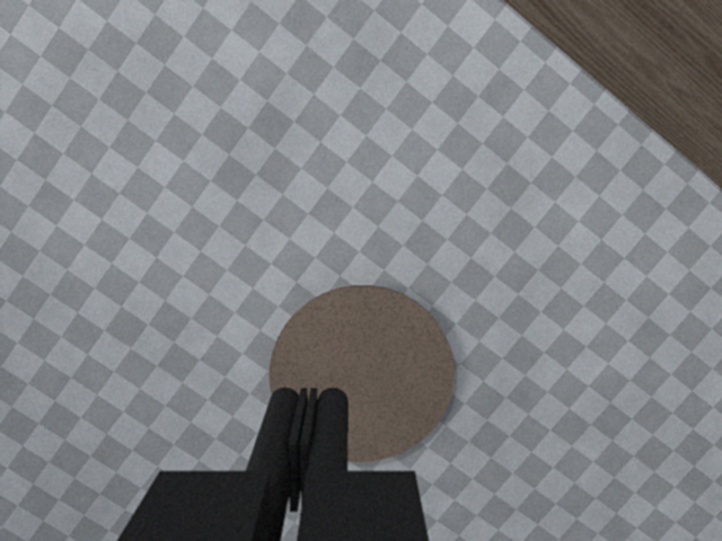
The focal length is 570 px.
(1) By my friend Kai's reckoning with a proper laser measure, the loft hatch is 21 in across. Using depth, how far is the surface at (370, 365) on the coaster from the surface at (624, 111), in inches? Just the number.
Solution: 6.8
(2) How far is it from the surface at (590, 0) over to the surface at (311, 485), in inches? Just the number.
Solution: 44.9
